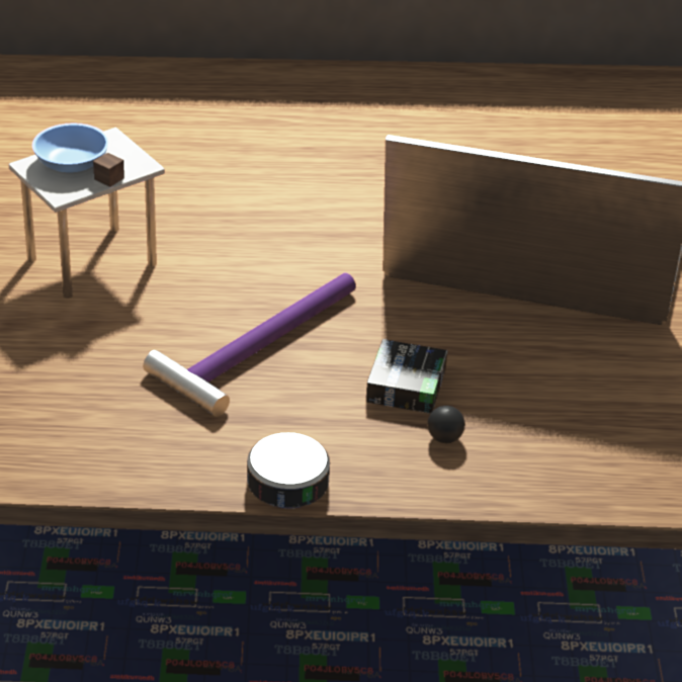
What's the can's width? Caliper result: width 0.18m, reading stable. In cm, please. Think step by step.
Physical size = 18.0 cm (your figure)
There's nothing to calculate: the width is 18.0 cm.
